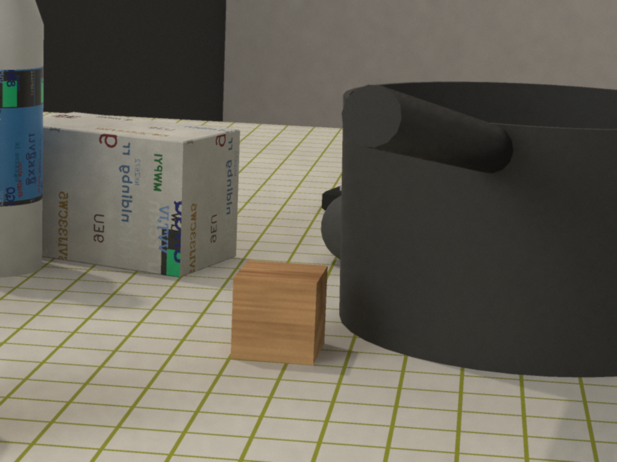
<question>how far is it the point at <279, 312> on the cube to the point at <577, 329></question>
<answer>13.6cm.</answer>
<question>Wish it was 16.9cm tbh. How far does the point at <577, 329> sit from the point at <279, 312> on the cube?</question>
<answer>13.6cm.</answer>
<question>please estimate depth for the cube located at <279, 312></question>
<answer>71.2cm.</answer>
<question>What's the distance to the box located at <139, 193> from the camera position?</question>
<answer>87.8cm.</answer>
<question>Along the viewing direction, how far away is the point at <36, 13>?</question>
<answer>85.4cm.</answer>
